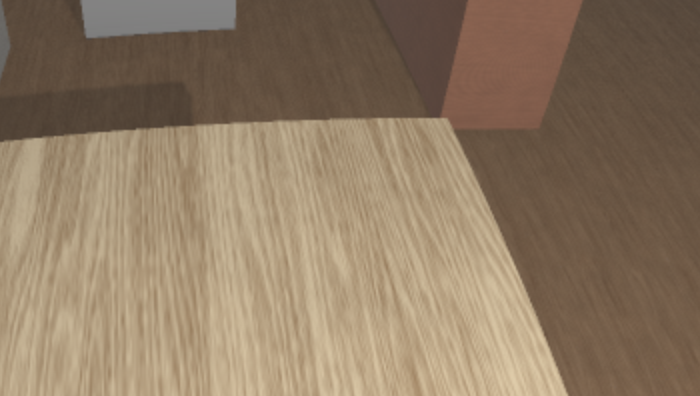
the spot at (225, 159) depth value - 63 centimetres
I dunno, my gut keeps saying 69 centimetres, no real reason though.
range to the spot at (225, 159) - 63 centimetres
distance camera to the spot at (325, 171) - 64 centimetres
